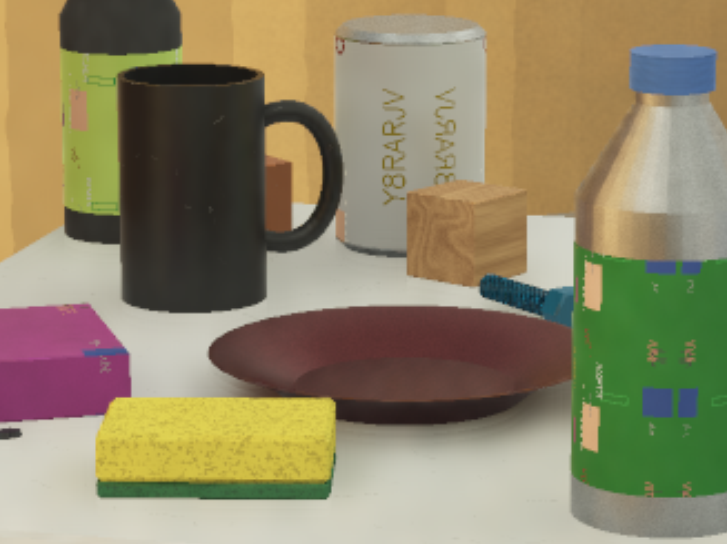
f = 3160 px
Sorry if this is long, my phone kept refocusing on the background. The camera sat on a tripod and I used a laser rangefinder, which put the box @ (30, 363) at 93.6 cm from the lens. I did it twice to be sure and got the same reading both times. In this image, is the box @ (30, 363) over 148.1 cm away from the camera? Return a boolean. False
